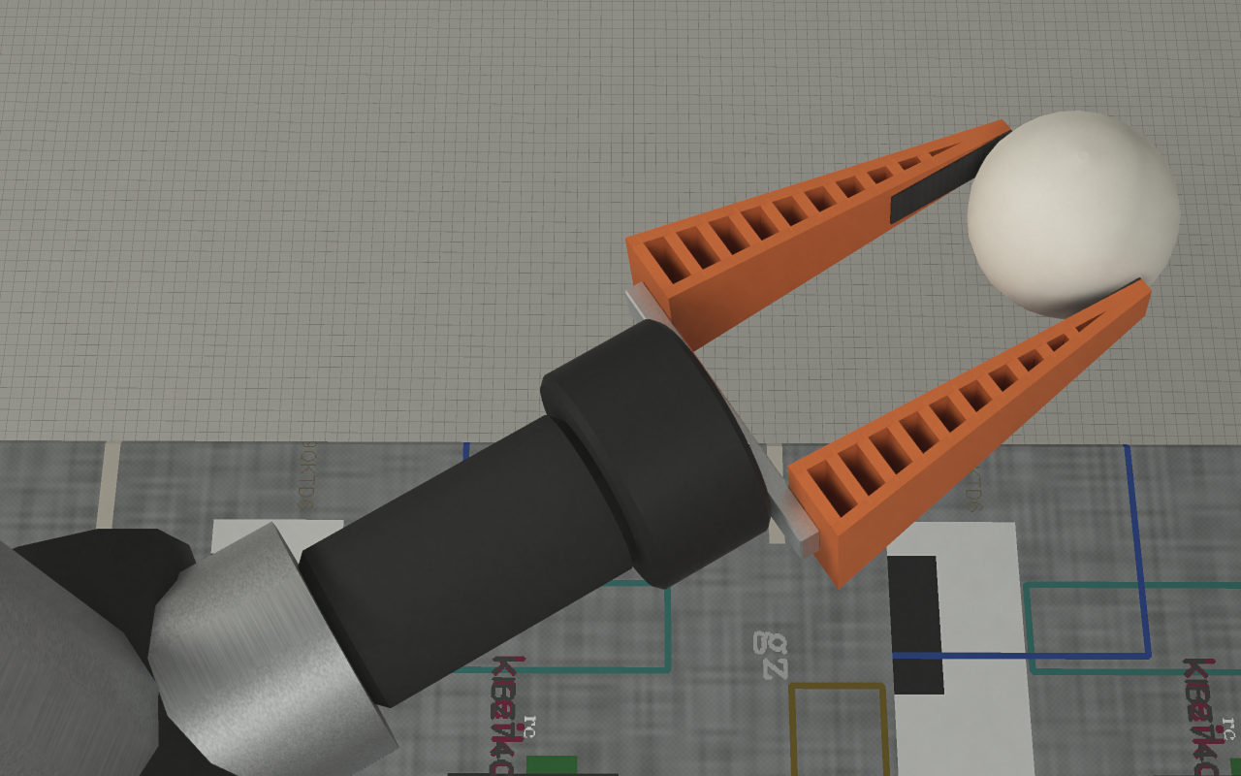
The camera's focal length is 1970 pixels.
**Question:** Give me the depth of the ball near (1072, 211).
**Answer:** 51 cm

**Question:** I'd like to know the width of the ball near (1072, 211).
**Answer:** 5.5 cm

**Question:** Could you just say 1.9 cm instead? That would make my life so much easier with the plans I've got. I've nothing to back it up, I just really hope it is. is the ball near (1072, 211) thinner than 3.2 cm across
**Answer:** no

